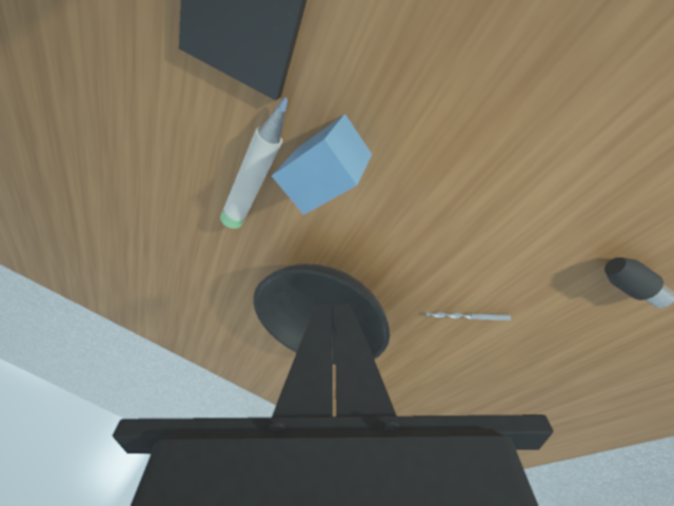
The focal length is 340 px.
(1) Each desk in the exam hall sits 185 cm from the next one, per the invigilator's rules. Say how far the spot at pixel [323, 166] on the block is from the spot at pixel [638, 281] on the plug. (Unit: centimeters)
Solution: 17 cm.
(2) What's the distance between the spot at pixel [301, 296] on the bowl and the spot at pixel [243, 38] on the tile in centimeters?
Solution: 18 cm.
